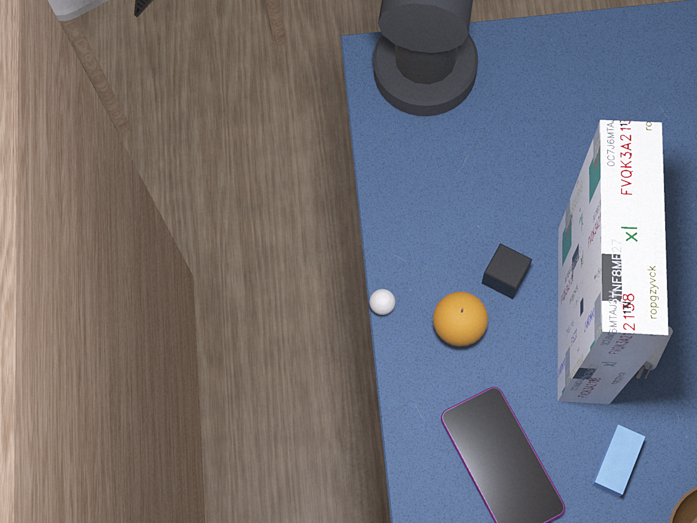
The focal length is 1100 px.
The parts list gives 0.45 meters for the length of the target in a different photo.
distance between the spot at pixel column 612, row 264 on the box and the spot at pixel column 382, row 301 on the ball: 0.324 meters.
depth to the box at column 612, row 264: 0.965 meters.
